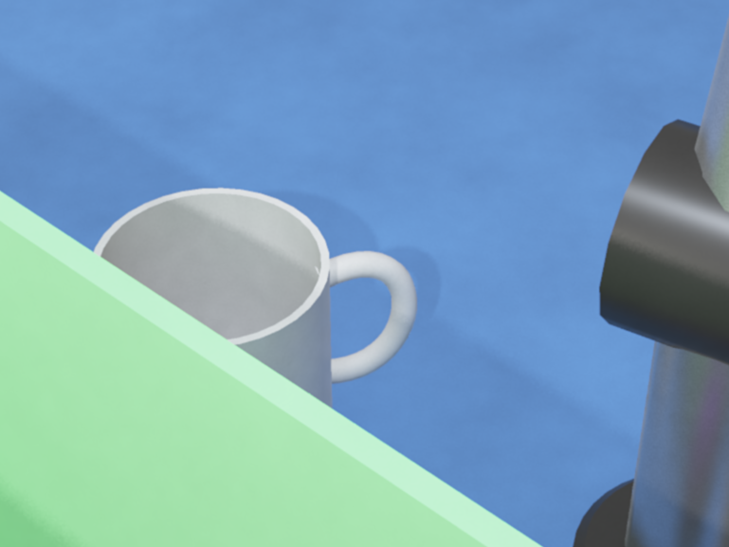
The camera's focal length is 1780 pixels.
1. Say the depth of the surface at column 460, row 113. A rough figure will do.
87 cm
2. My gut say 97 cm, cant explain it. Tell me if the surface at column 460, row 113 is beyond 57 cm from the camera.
yes
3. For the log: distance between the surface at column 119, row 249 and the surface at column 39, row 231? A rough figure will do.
21 cm
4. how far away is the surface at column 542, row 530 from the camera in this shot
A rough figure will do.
67 cm
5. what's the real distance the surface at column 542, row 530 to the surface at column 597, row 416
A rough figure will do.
6 cm
